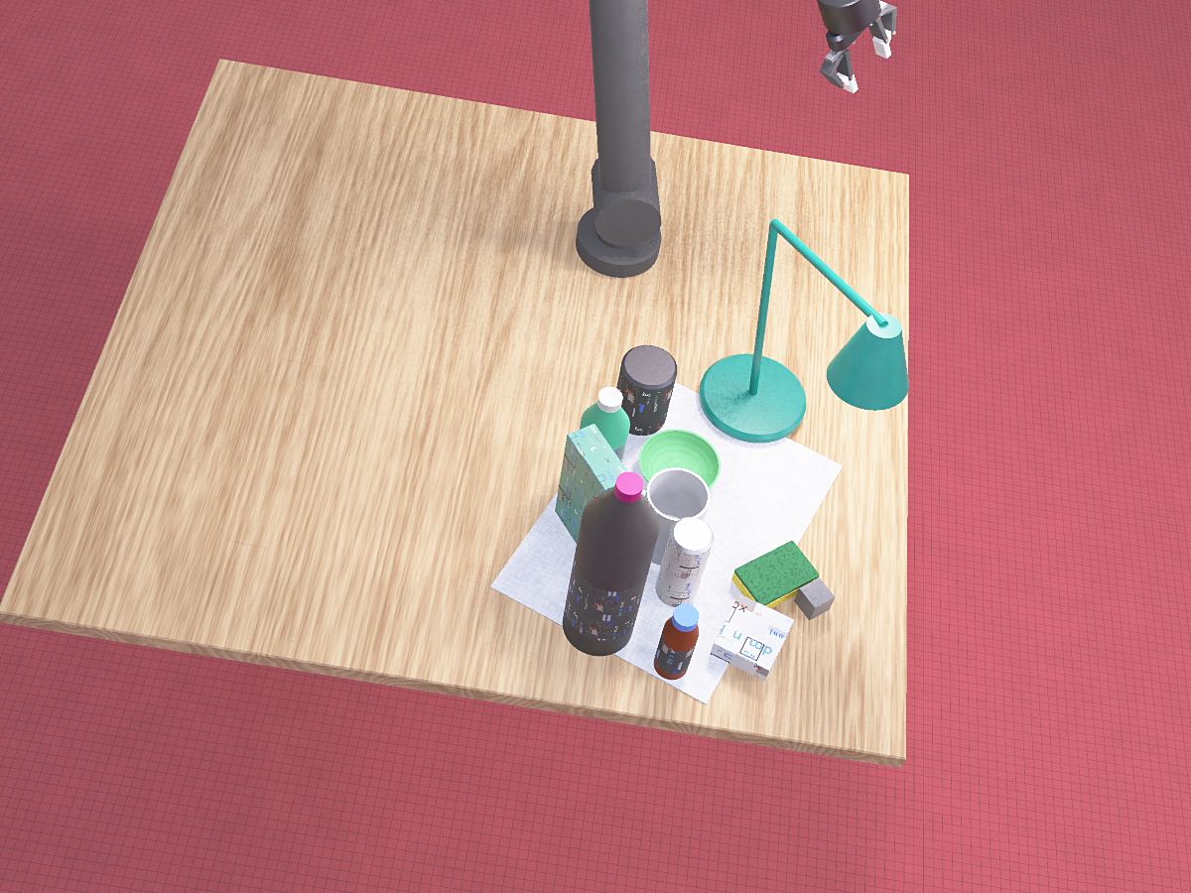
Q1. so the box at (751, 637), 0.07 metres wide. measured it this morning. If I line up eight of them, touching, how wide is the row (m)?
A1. 0.56 meters.

